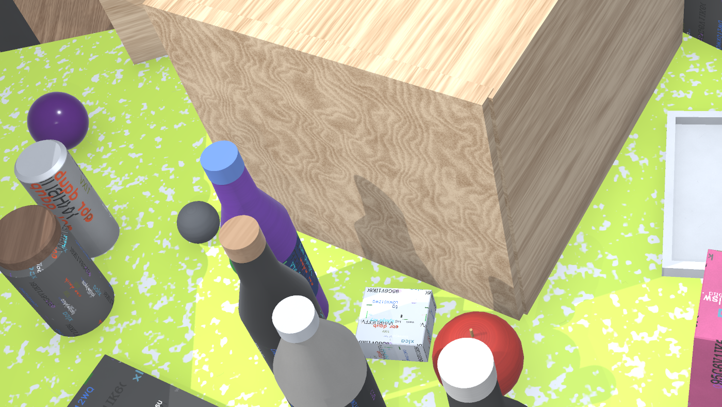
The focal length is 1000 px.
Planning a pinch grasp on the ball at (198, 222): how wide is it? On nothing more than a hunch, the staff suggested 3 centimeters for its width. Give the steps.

Depth: about 98.9 cm
Opposite edges: (183, 237), (213, 207)
Apparent size = sqrt((213 - 183)^2 + (237 - 207)^2) = 42 px
Actual size = depth * apparent size / focal length = 98.9 * 42 / 1000 = 4.2 cm
